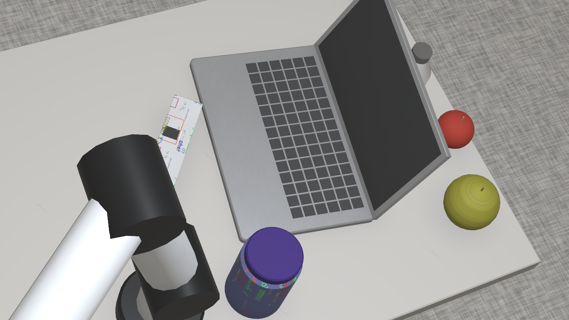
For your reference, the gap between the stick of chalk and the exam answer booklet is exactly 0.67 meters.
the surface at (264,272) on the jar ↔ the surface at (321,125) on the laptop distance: 0.34 meters.
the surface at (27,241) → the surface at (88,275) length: 0.46 meters.
